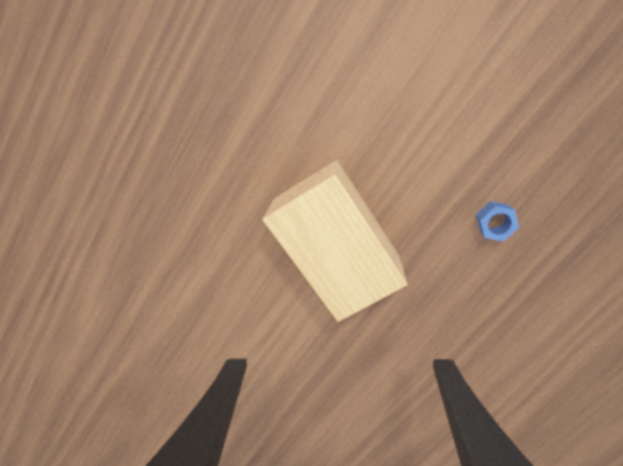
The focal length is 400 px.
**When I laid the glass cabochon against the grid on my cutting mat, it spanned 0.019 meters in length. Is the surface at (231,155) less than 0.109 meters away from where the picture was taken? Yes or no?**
No.

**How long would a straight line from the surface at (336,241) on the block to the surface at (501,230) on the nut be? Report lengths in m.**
Estimated: 0.066 meters.

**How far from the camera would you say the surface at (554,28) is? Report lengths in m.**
Somewhere near 0.126 meters.

